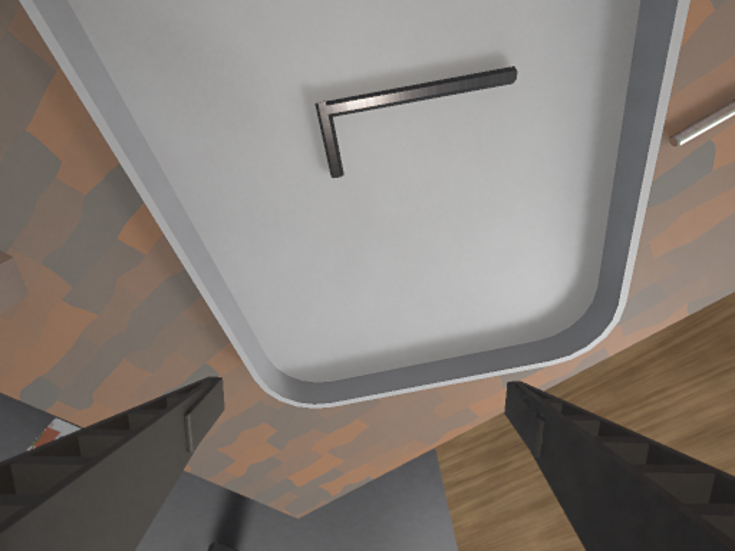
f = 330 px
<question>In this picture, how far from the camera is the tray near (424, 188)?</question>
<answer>The tray near (424, 188) sits about 0.145 m away.</answer>
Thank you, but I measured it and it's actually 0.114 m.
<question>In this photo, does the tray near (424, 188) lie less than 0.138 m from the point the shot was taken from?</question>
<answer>yes</answer>
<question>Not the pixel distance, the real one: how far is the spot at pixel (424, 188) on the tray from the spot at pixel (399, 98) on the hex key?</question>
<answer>Straight line: 0.03 m.</answer>
